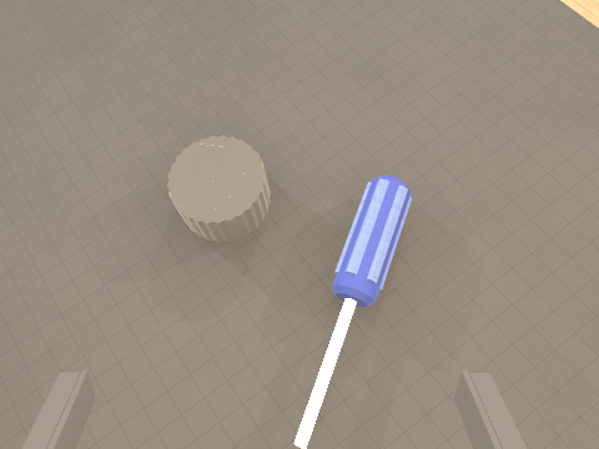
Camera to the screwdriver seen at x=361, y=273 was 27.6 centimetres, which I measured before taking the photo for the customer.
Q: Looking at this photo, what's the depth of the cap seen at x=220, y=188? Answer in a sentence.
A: The depth of the cap seen at x=220, y=188 is 29.5 centimetres.
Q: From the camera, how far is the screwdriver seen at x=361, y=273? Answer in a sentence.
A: Seen from the camera, the screwdriver seen at x=361, y=273 lies at a depth of 27.6 centimetres.
